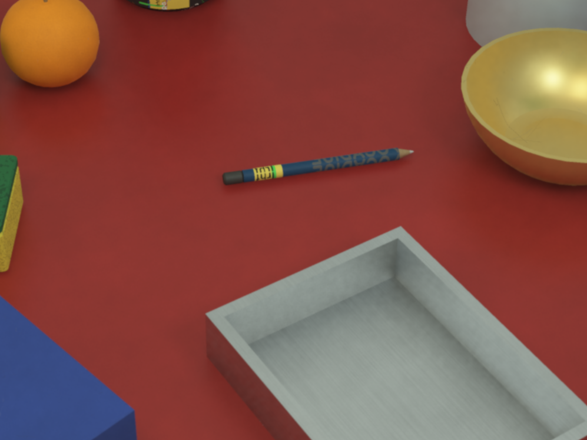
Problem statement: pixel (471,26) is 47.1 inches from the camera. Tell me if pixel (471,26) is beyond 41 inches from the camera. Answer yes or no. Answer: yes
